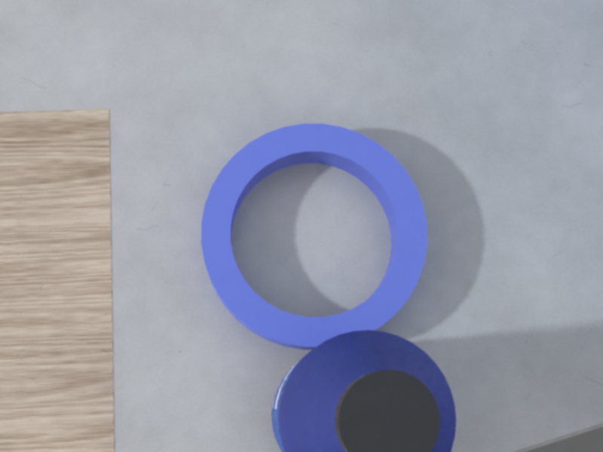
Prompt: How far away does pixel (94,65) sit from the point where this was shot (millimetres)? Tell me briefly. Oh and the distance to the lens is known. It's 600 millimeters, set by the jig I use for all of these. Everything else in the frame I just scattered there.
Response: Based on your figure, 600 millimeters.

